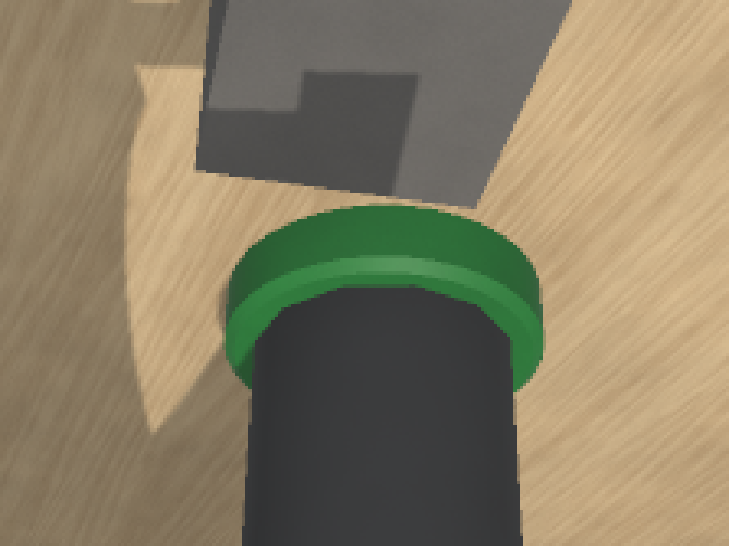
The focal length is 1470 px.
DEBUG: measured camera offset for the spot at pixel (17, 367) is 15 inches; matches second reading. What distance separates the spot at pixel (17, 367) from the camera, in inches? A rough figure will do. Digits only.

15

